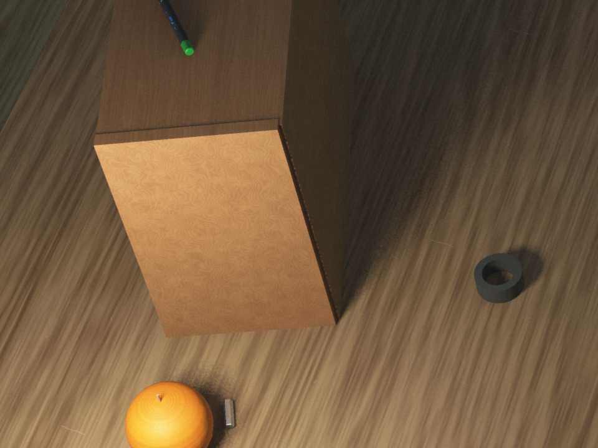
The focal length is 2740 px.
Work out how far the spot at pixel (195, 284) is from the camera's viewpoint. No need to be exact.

Roughly 265 cm

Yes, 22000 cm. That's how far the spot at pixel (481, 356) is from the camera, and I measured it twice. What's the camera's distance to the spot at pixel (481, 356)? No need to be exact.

22000 cm can't be right. It looks like about 263 cm.

